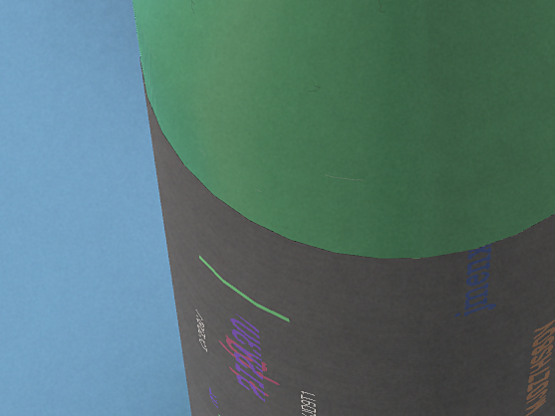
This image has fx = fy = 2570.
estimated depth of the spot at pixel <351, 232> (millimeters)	321
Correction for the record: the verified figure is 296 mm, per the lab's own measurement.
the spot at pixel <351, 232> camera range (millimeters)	296
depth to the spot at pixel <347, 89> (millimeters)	278
